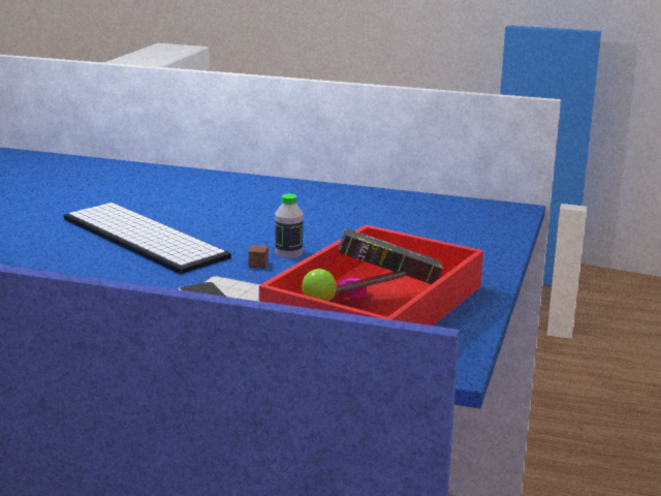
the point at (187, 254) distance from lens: 209 cm.
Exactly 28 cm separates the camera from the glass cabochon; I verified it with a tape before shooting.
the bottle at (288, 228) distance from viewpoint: 211 cm.
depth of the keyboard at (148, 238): 218 cm.
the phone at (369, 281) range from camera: 187 cm.
